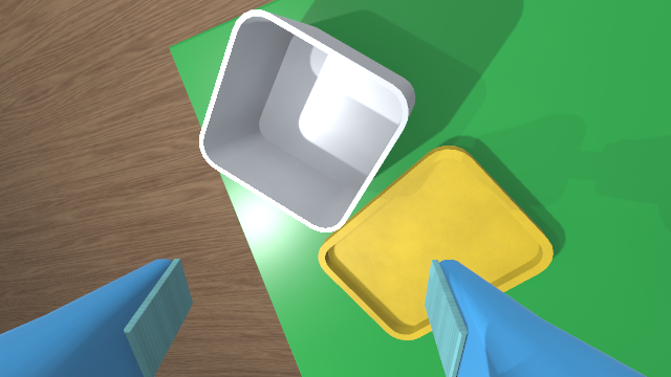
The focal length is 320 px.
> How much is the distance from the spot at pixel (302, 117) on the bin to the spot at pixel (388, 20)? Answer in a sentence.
Taking depth into account, the spot at pixel (302, 117) on the bin and the spot at pixel (388, 20) are 8.5cm apart.
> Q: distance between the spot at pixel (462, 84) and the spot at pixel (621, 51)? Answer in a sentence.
The 3D distance between the spot at pixel (462, 84) and the spot at pixel (621, 51) comes to 8.1cm.
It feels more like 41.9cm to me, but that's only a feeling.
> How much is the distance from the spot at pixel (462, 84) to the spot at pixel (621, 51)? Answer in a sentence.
Measured point to point, the spot at pixel (462, 84) and the spot at pixel (621, 51) are 8.1cm apart.
